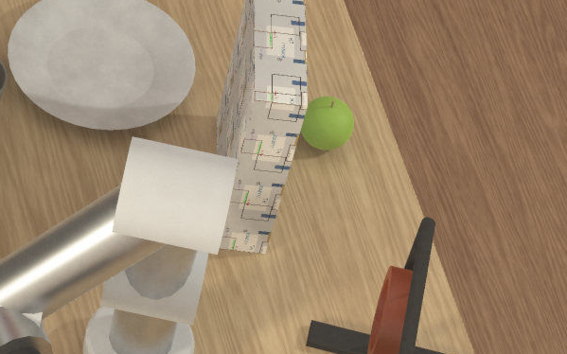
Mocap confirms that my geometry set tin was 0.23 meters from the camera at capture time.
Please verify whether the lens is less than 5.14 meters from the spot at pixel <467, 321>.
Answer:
Yes.
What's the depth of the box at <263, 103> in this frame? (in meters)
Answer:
2.29
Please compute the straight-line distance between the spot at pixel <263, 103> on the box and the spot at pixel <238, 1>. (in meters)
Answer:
0.46
